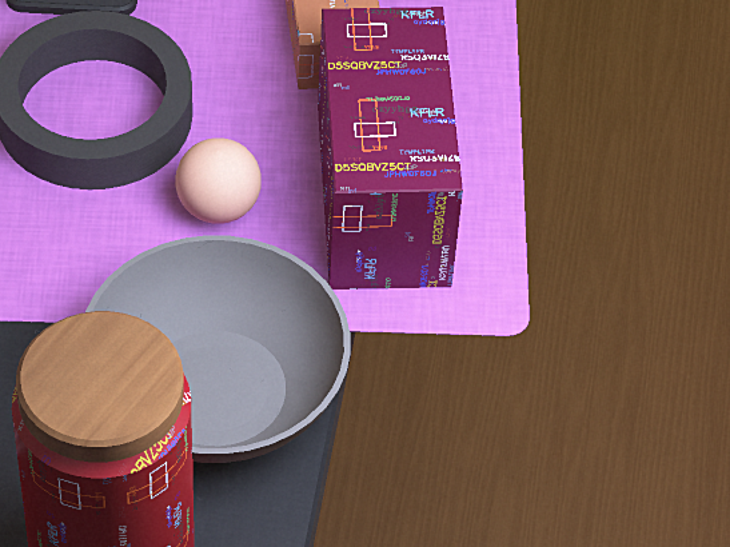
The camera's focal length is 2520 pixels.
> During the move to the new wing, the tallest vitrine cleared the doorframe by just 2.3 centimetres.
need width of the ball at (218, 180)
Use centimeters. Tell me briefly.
4.1 centimetres, roughly.
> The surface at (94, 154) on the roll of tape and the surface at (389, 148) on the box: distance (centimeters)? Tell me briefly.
Roughly 15.8 centimetres.
